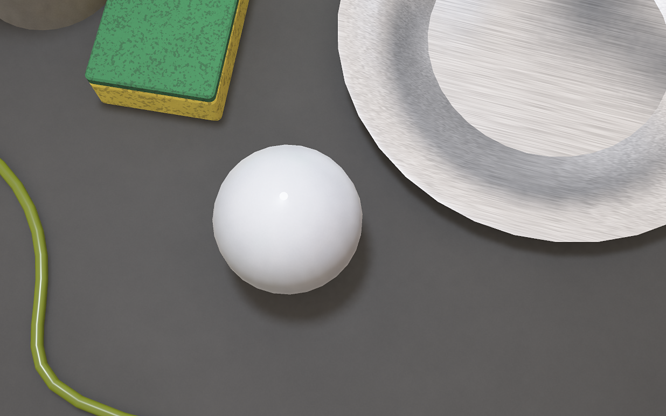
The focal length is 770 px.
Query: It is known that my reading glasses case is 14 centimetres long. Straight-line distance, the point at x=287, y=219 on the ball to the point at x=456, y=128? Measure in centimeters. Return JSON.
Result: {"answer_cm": 11.9}
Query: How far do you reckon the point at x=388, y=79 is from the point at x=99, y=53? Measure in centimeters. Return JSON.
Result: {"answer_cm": 14.3}
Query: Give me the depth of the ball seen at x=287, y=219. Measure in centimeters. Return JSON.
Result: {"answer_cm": 31.3}
